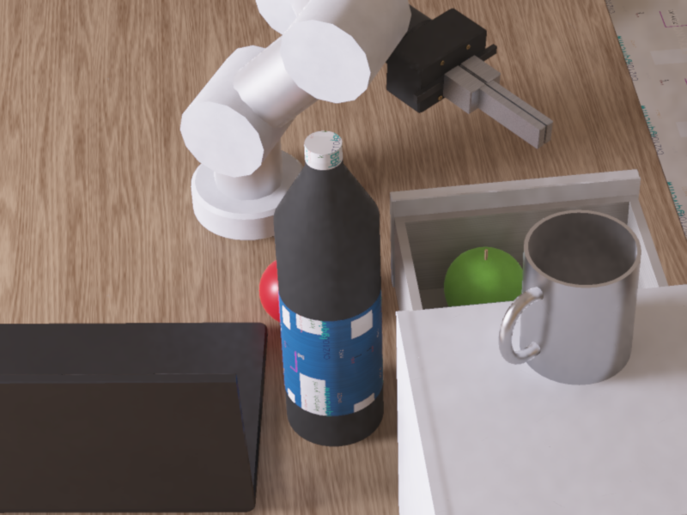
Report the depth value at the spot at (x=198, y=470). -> about 5.2ft
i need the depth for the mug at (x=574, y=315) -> about 4.5ft
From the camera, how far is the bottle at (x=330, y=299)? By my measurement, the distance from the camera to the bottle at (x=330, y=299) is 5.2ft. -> 5.2ft
